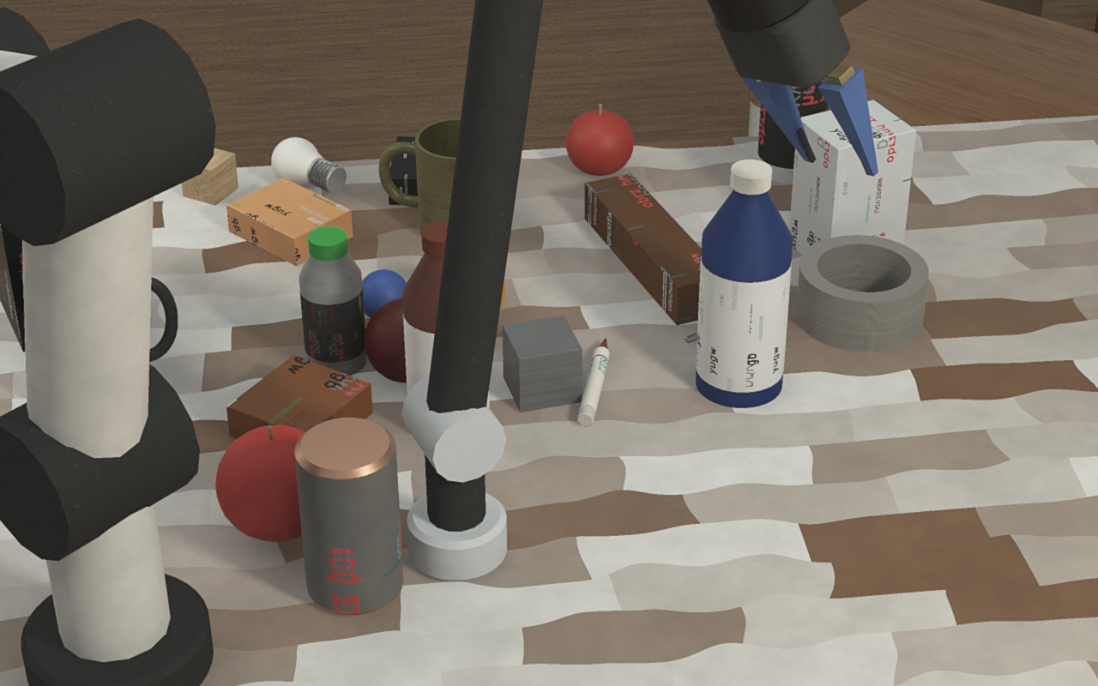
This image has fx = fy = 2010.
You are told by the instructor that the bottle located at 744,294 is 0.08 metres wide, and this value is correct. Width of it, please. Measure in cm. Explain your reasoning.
Actual span: about 8.0 cm (as stated)
No estimate is needed, so the answer is 8.0 cm.
